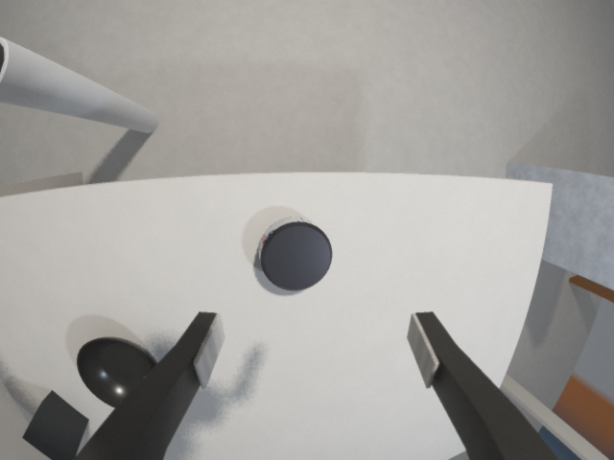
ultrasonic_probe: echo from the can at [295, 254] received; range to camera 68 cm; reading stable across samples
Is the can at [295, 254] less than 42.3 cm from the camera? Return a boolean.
False

